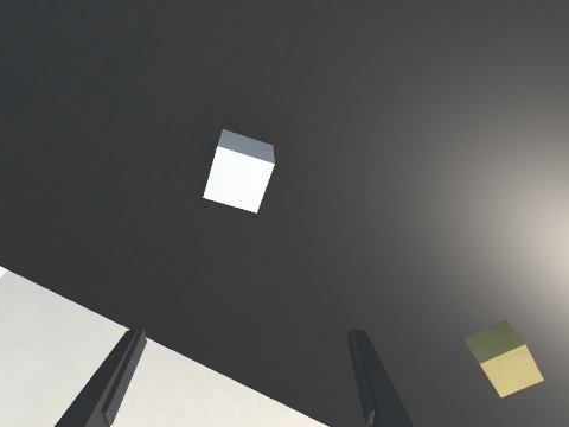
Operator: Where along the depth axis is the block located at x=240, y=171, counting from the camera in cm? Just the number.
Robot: 19.4
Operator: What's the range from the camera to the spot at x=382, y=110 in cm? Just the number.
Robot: 21.5
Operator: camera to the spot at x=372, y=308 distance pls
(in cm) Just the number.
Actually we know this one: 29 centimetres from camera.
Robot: 29
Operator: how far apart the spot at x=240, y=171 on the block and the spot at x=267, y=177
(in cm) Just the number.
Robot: 1.5
